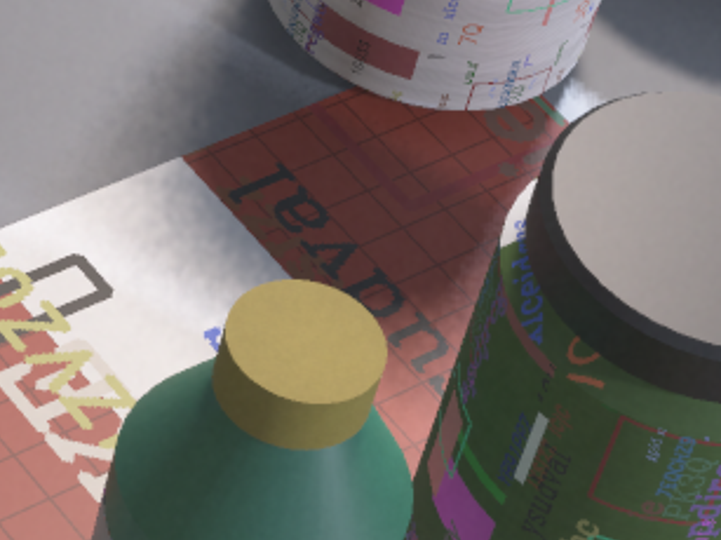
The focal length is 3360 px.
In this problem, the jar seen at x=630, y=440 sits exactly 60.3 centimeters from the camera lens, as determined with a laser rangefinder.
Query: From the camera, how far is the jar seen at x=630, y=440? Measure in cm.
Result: 60.3
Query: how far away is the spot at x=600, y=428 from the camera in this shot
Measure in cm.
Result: 60.4
